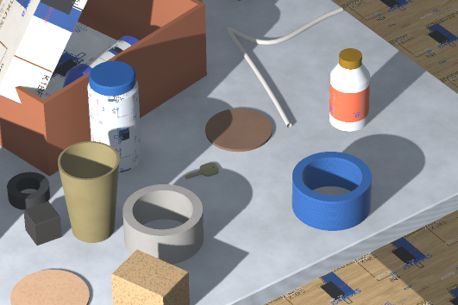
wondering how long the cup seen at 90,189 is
about 13 centimeters
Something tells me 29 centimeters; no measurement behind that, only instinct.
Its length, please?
about 13 centimeters
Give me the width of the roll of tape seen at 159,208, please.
about 10 centimeters
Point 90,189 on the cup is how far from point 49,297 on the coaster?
about 14 centimeters
